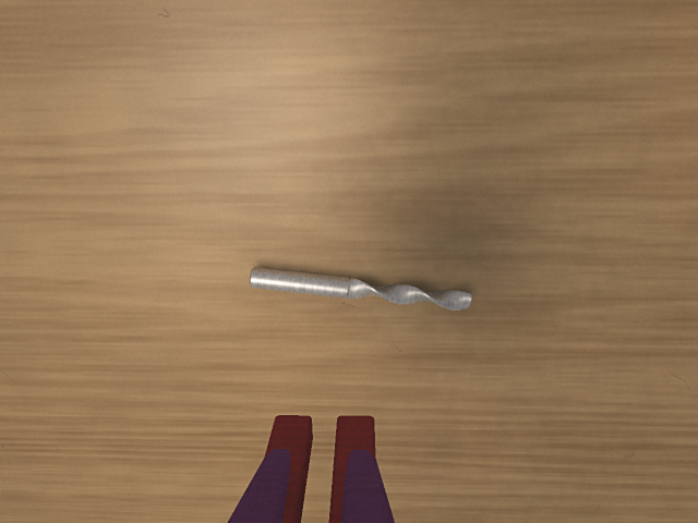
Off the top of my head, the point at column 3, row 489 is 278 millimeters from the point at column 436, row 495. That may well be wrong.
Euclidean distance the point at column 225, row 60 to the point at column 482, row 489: 258 millimeters
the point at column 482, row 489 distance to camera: 268 millimeters
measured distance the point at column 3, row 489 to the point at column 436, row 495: 255 millimeters
